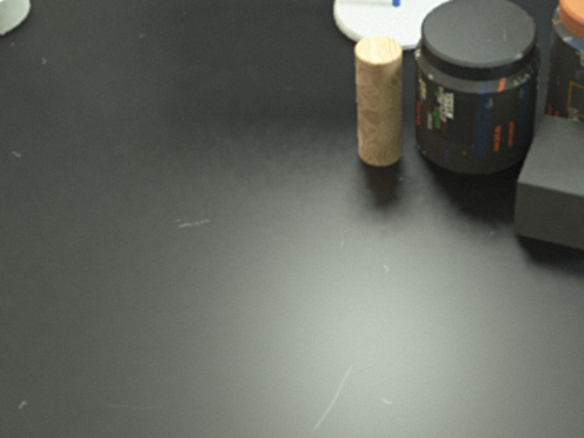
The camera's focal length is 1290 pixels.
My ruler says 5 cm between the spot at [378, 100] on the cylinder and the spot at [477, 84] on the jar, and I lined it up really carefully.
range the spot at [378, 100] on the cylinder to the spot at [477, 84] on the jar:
5 cm
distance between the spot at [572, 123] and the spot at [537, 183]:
5 cm
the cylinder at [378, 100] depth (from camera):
63 cm
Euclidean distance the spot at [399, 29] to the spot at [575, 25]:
16 cm
